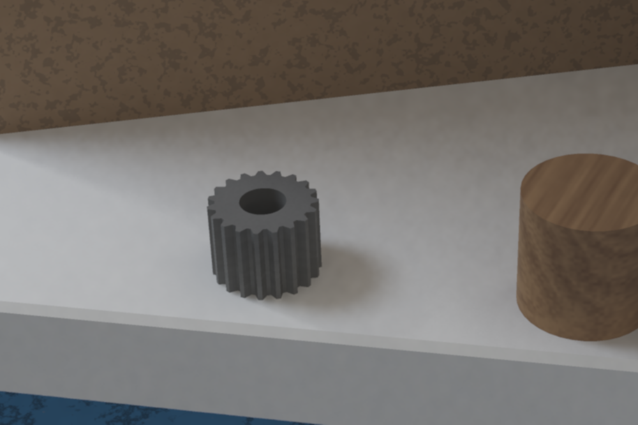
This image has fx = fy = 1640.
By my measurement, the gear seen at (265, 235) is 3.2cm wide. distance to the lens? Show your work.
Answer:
Physical size ≈ 3.2 cm (as stated)
Edge pixels: (209, 237), (319, 232)
Apparent size = √((319 − 209)² + (237 − 232)²) = 110 px
Depth = focal length × physical size ÷ apparent size = 1640 × 3.2 ÷ 110 = 47.7 cm
